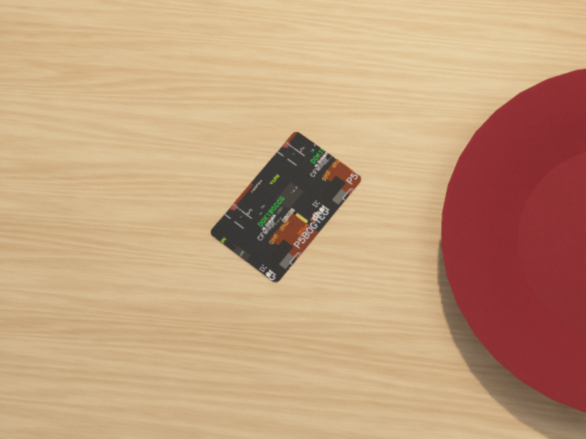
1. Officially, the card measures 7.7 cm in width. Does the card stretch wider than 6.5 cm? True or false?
true
